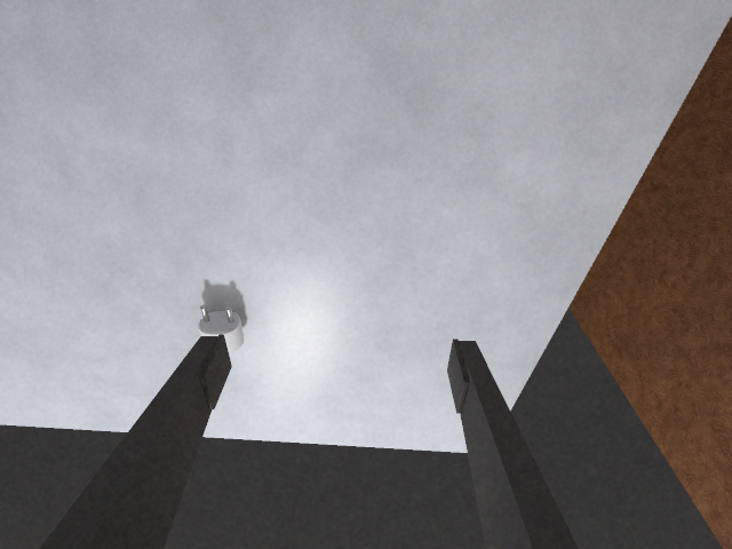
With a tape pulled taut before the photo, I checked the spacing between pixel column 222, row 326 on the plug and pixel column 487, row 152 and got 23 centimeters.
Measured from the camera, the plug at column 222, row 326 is 30 centimeters away.
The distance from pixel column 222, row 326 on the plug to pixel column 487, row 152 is 23 centimeters.
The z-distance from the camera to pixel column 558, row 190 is 25 centimeters.
